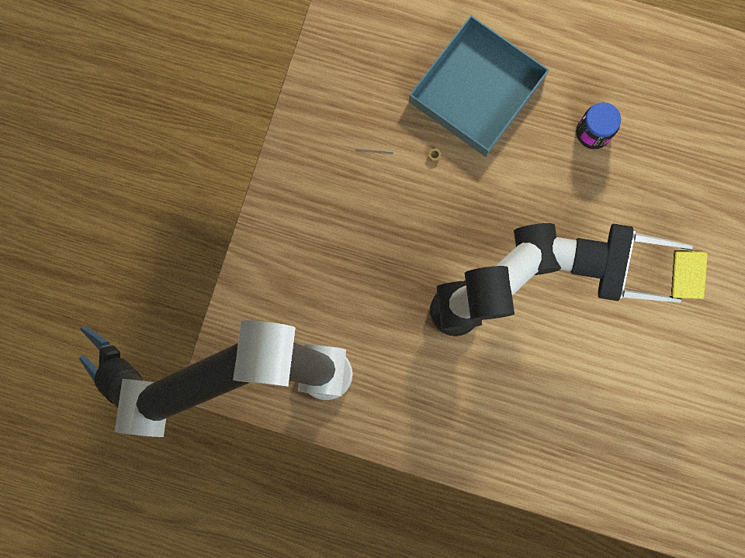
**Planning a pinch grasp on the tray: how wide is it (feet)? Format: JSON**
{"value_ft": 0.7}

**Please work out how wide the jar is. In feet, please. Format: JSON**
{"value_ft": 0.3}

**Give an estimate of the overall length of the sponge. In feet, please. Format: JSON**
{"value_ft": 0.3}

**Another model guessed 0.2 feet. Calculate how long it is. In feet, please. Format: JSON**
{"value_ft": 0.3}

